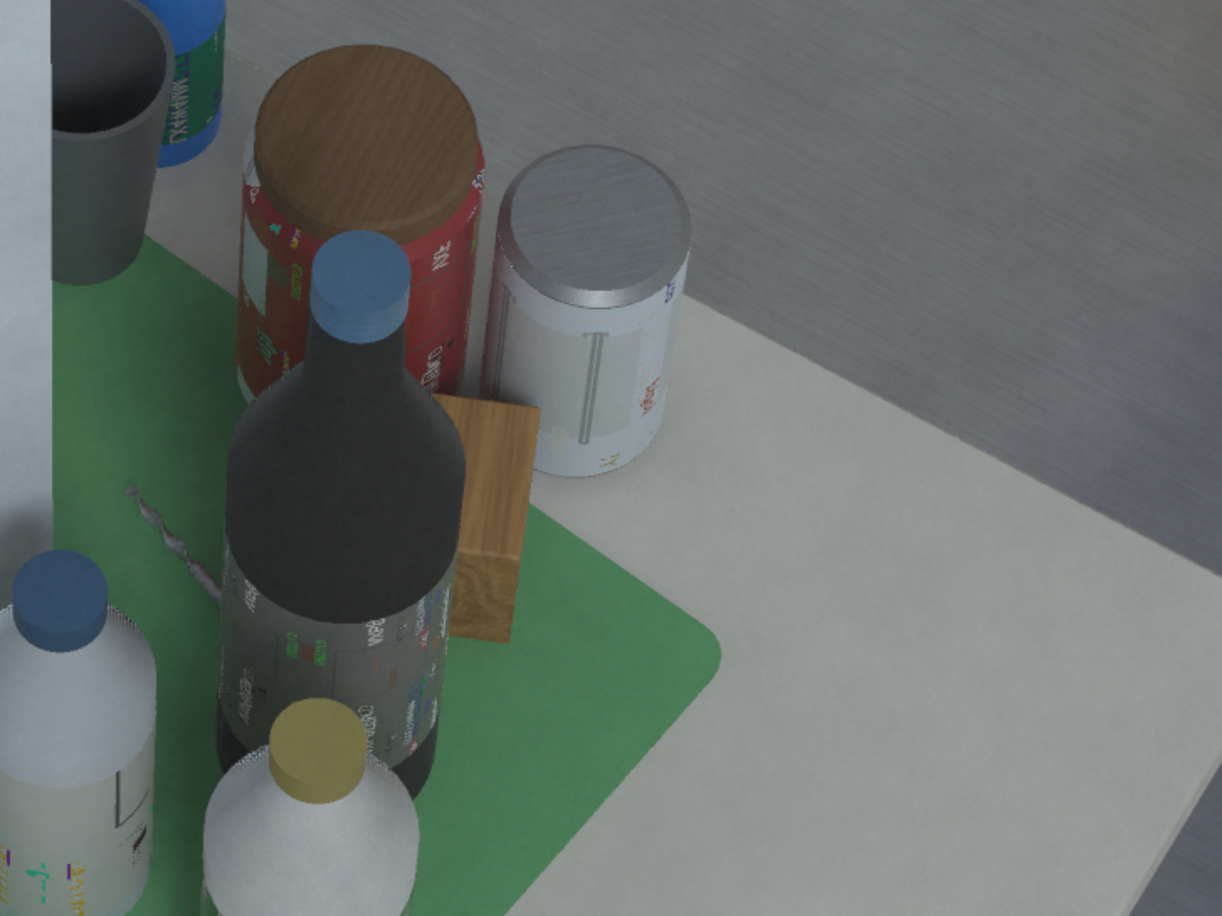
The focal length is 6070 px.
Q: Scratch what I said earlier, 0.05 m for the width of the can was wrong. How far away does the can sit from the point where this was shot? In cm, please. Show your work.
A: Real span ≈ 6.4 cm
Endpoints: (490, 296), (676, 326)
Span in pixels = √((676 - 490)² + (326 - 296)²) = 188 px
Depth = focal length × real span / span in pixels = 6070 × 6.4 / 188 = 206.6 cm
